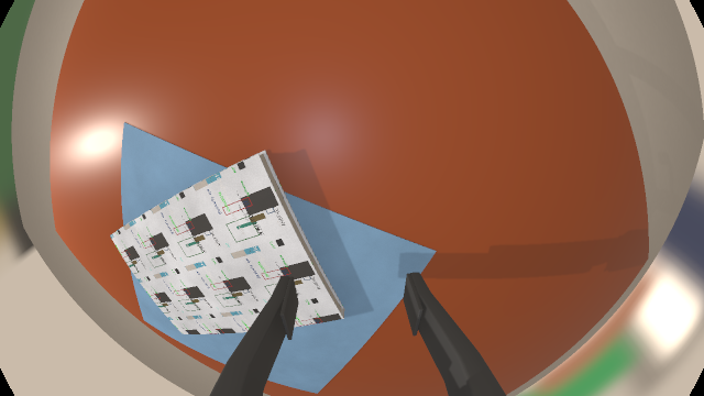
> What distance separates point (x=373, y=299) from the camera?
19.7 centimeters
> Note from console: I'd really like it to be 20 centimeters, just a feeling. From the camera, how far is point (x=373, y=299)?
19.7 centimeters
